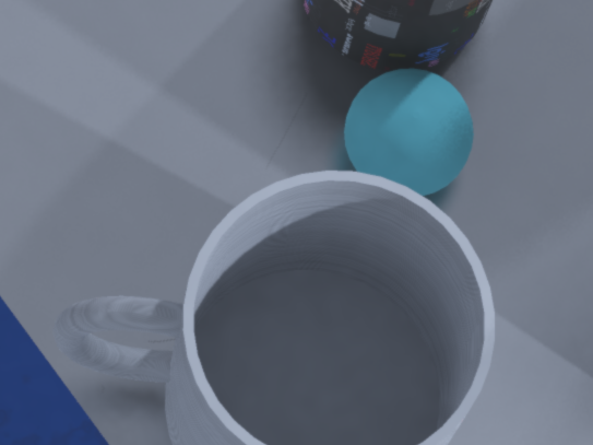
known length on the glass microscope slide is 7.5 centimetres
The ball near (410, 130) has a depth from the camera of 112 centimetres.
